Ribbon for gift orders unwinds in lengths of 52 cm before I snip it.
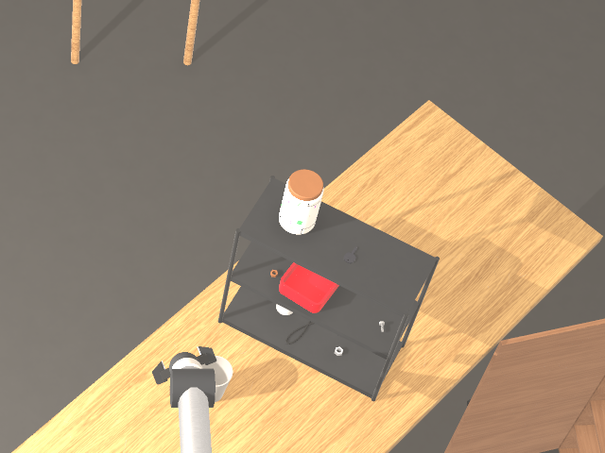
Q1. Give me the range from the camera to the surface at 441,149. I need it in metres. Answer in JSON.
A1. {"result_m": 4.47}

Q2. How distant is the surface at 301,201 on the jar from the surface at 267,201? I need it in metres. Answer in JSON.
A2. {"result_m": 0.17}

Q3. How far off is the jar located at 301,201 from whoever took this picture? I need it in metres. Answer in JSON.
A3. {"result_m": 3.62}

